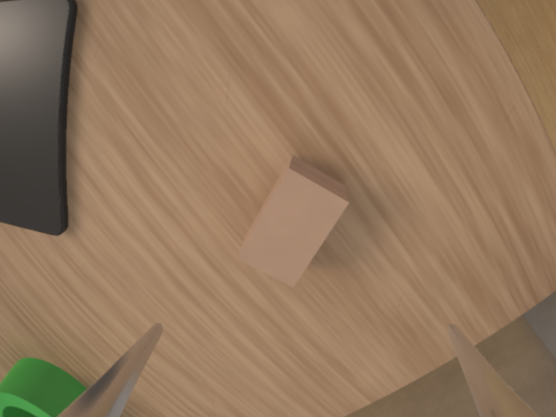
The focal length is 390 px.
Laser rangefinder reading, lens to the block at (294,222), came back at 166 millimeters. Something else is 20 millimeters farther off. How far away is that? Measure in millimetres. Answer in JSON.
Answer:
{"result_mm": 186}
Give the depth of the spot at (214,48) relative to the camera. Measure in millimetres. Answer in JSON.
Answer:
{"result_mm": 169}
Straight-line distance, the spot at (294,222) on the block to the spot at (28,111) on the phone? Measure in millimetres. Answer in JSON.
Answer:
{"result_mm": 156}
